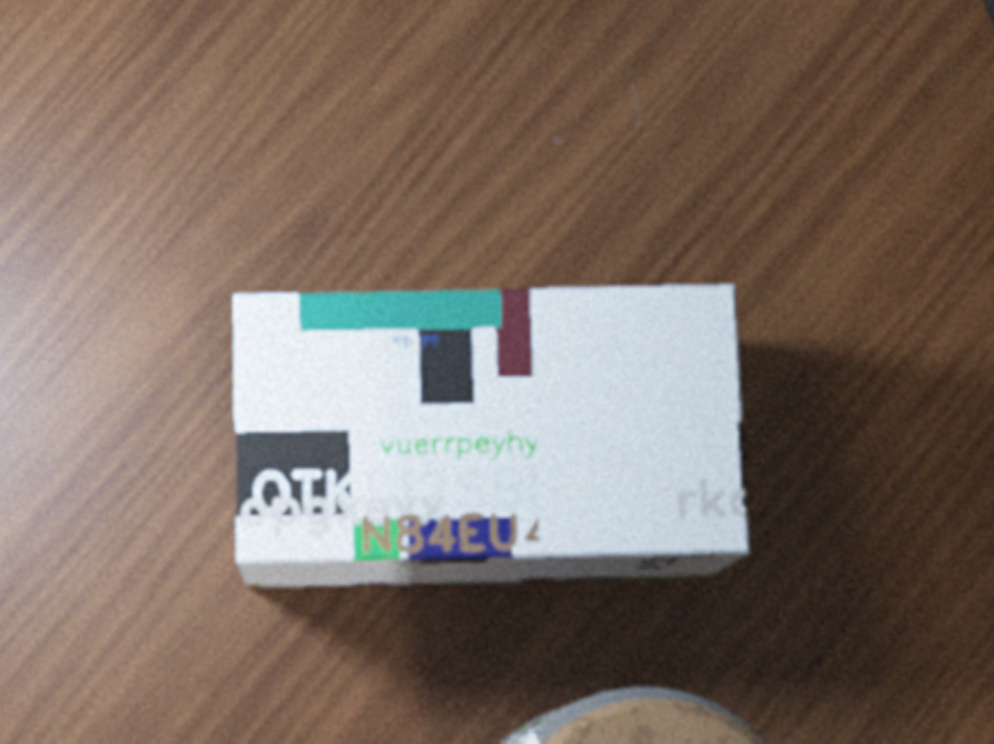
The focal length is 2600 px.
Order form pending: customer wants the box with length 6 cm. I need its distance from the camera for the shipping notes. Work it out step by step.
True size: about 12.2 cm
Endpoints: (237, 440), (740, 430)
Size in the image = sqrt((740 - 237)^2 + (440 - 430)^2) = 503 px
Distance = focal length * true size / size in the image = 2600 * 12.2 / 503 = 63.1 cm
